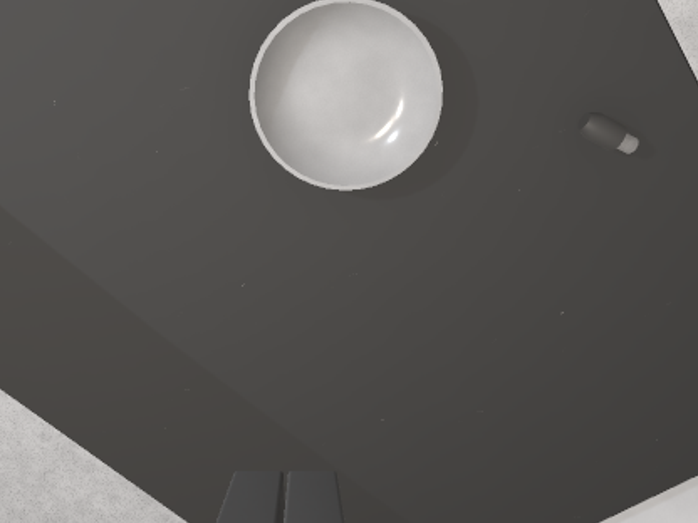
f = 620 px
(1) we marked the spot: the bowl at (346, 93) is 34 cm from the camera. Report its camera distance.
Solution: 34 cm
